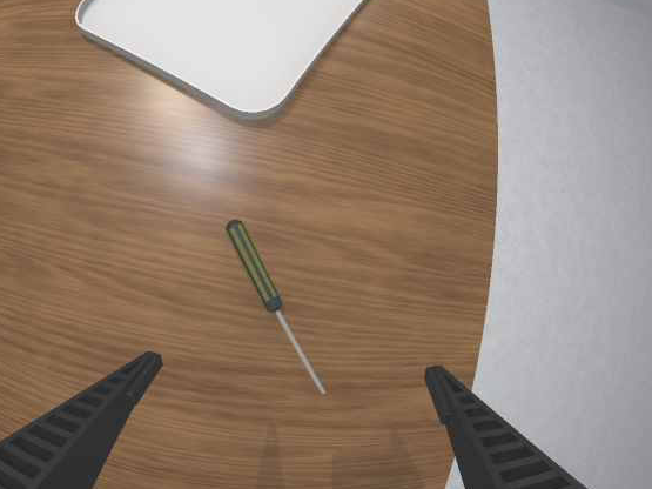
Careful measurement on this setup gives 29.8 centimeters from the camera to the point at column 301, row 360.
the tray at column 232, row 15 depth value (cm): 29.4
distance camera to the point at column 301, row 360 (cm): 29.8
